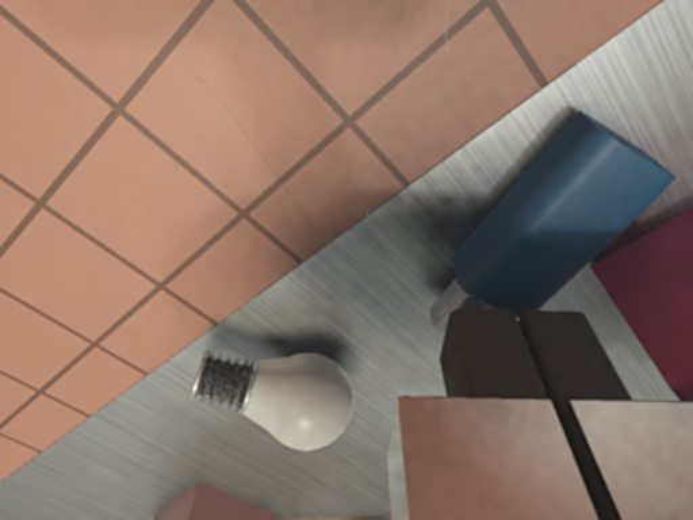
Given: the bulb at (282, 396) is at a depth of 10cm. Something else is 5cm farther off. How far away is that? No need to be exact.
15cm.

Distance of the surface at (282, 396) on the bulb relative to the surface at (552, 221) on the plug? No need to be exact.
About 6cm.

